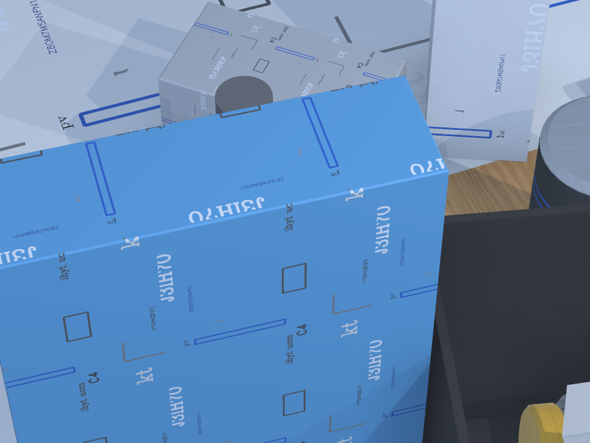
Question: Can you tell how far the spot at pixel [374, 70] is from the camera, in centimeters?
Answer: 104

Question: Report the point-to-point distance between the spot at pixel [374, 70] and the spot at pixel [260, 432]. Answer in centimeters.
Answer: 30.2

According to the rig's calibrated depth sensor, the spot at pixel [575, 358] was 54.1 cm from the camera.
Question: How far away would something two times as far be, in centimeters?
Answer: 108.2

